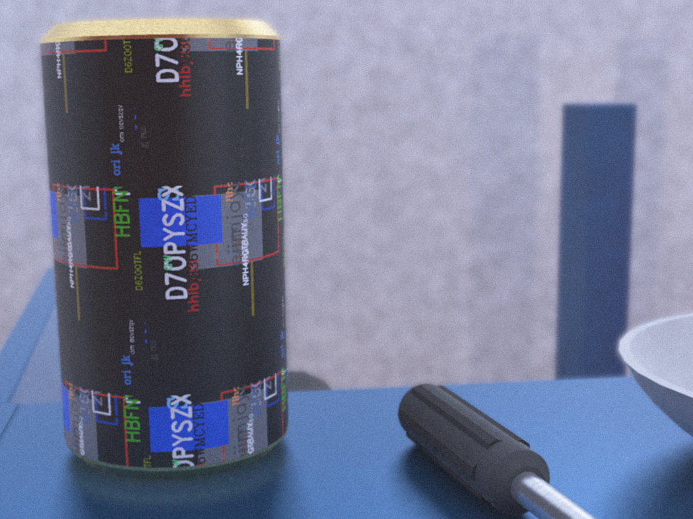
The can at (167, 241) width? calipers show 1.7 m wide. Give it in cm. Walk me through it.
1.7 m can't be right, so I'll go by the picture.
Distance ≈ 28.0 cm
Opposite edges: (53, 251), (284, 245)
Size in the image = √((284 − 53)² + (251 − 245)²) = 231 px
Focal length ≈ 1020 px
Physical size = distance × size in the image ÷ focal length = 28.0 × 231 ÷ 1020 = 6.3 cm
